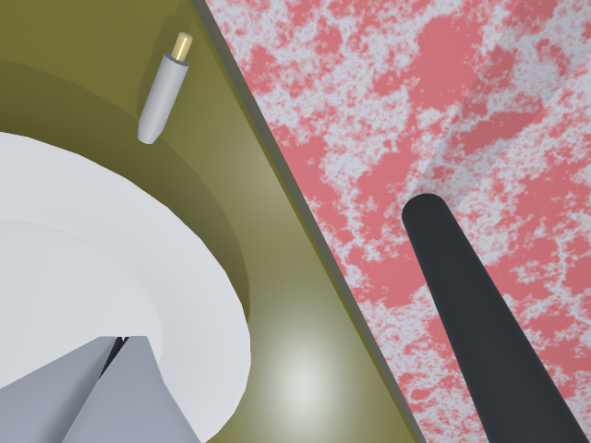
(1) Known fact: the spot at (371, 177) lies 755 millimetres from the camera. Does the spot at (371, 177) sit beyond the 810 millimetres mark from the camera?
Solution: No
